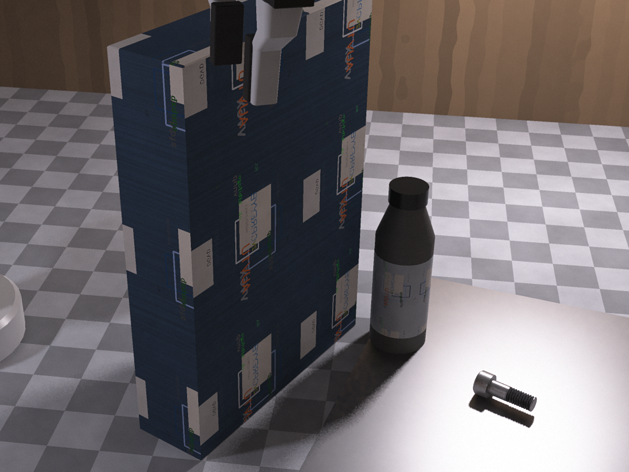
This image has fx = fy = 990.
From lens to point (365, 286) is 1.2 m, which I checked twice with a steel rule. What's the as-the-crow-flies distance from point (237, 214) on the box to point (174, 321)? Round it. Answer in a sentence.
A straight line from point (237, 214) on the box to point (174, 321) would be 0.11 m long.

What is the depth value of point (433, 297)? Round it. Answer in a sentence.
Seen from the camera, point (433, 297) lies at a depth of 1.18 m.

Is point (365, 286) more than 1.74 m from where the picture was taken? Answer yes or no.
no

